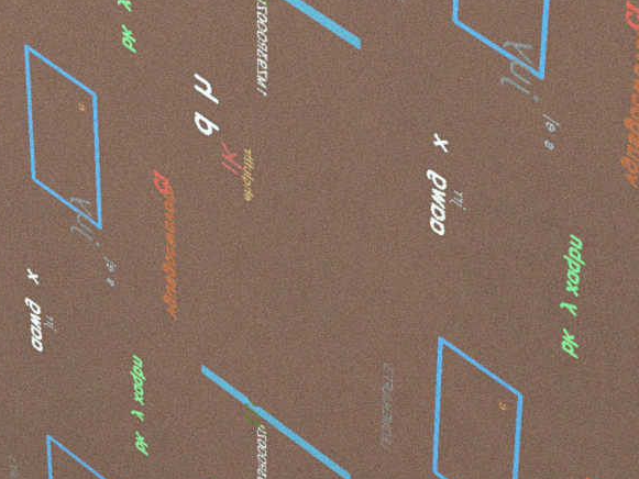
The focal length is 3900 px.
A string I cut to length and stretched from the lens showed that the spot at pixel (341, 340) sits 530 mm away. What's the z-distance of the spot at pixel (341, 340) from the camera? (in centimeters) 53
